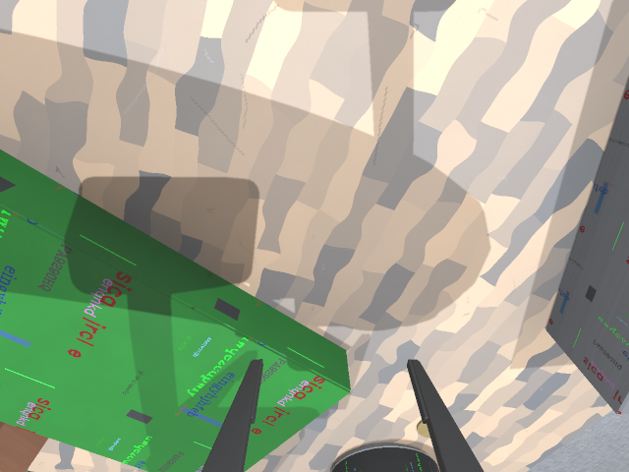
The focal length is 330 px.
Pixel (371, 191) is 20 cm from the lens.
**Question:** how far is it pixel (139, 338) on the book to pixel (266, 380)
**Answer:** Straight line: 8.7 cm.

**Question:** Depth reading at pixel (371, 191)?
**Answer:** The answer is 20 cm.

